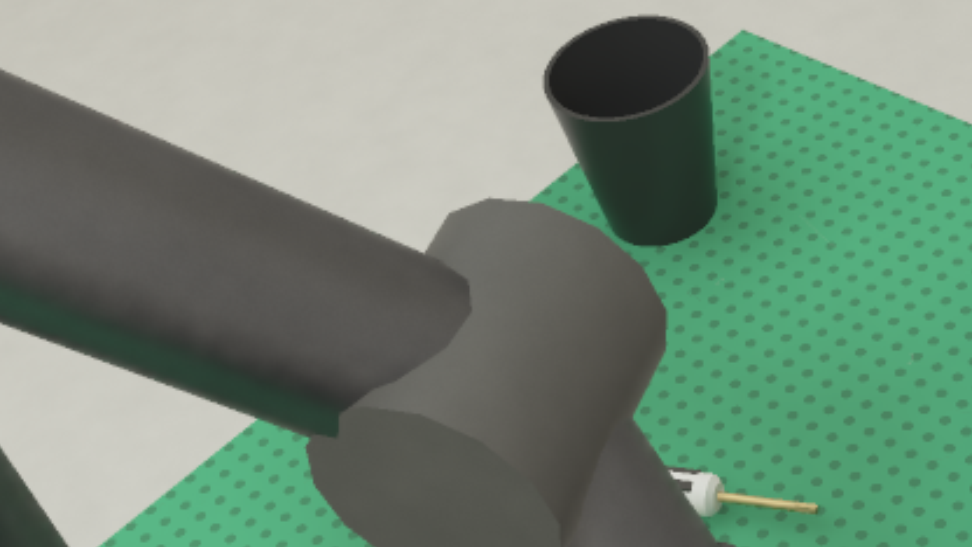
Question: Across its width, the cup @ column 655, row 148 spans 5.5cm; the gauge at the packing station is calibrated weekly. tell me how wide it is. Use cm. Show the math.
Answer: Real size = 5.5 cm (as stated)
So the width is 5.5 cm.
